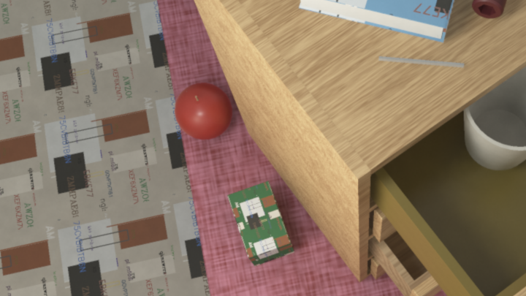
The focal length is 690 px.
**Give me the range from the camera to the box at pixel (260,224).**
Approximately 35 inches

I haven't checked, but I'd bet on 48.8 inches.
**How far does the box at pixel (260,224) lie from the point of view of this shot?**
Approximately 35 inches

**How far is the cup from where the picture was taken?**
Approximately 24.8 inches

